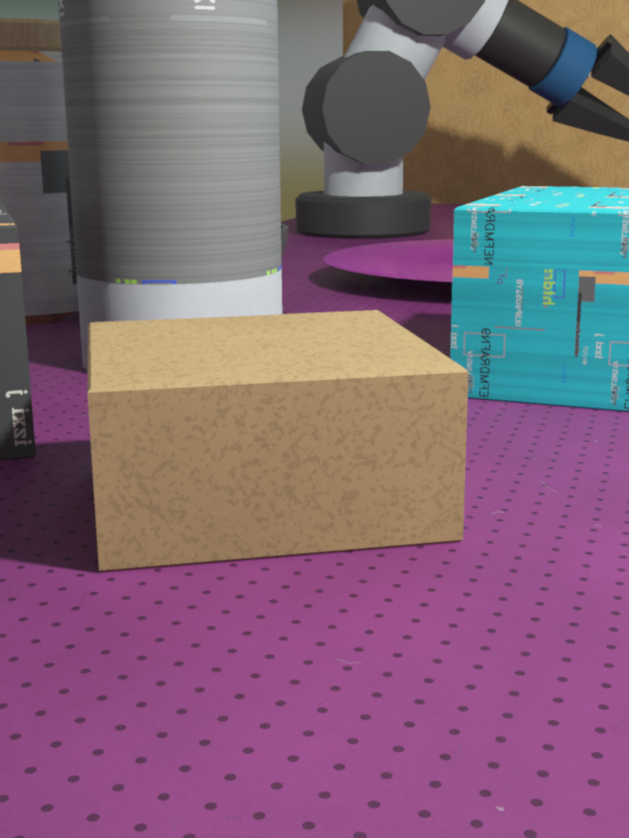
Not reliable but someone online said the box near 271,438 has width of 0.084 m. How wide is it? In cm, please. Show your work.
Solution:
Distance from the camera ~ 25.5 cm
Edge pixels: (91, 447), (466, 422)
Apparent size = sqrt((466 - 91)**2 + (447 - 422)**2) = 376 px
Focal length ~ 1080 px
True size = distance from the camera * apparent size / focal length = 25.5 * 376 / 1080 = 8.9 cm
